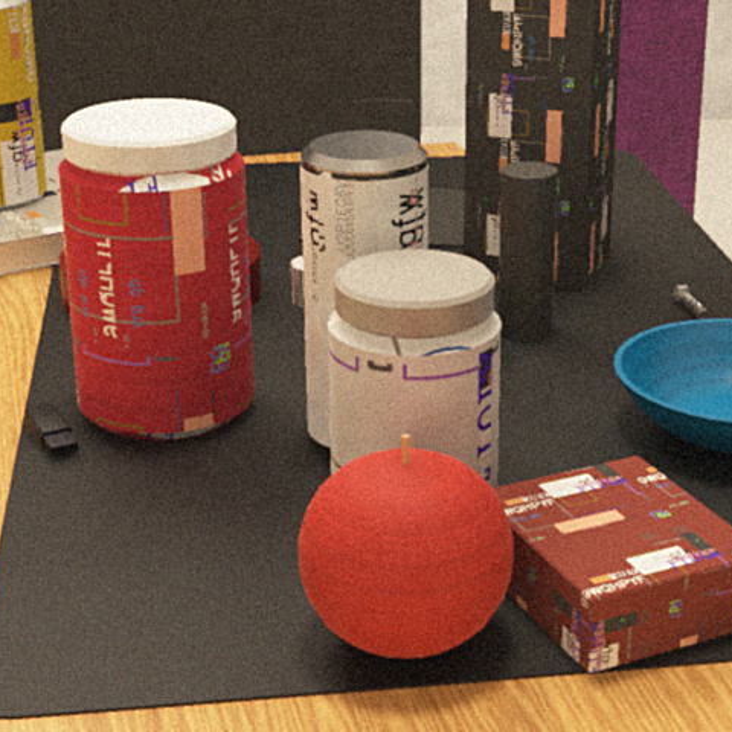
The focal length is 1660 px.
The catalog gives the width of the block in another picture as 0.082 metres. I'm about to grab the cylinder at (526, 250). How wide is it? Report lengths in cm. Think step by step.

Depth ~ 83.0 cm
Endpoints: (499, 251), (554, 252)
Apparent size = sqrt((554 - 499)**2 + (252 - 251)**2) = 55 px
Actual size = depth * apparent size / focal length = 83.0 * 55 / 1660 = 2.8 cm
